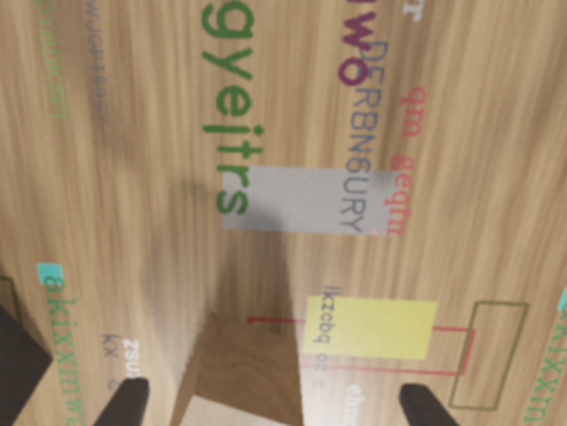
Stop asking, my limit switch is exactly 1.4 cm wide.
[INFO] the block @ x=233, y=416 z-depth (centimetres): 13.3
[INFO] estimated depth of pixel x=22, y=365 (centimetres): 15.9
